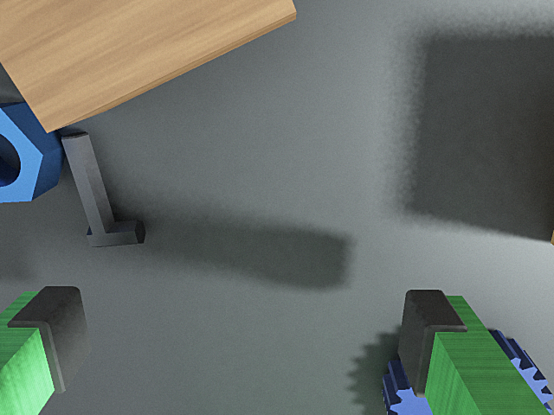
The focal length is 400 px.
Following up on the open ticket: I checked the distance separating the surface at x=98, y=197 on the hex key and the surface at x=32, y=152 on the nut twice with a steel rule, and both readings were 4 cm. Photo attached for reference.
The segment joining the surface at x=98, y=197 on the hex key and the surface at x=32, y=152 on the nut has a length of 4 cm.
